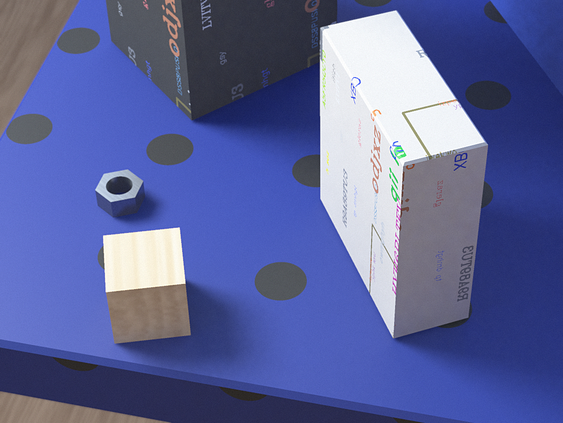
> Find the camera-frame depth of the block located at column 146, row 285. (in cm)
approximately 45.4 cm
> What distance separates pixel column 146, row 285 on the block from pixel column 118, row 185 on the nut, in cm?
approximately 7.8 cm
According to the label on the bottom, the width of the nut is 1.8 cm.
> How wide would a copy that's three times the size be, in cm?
5.4 cm
